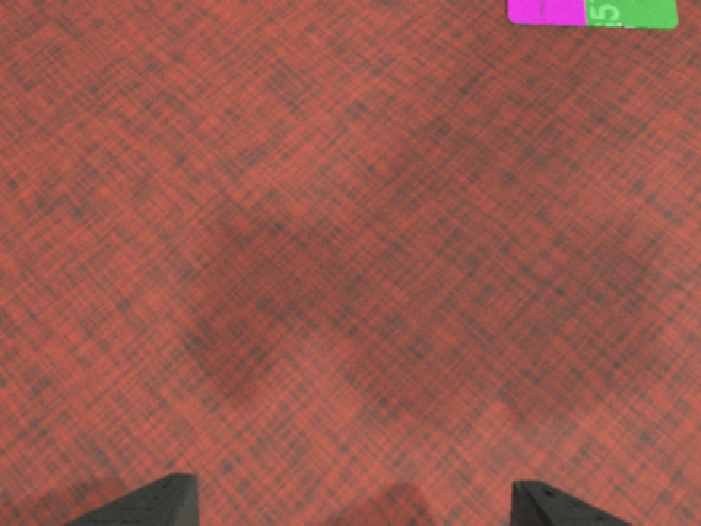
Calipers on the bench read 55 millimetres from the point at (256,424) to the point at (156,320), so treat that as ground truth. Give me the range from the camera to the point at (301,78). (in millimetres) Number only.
243
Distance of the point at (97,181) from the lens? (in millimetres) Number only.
228
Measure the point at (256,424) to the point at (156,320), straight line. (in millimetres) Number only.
55
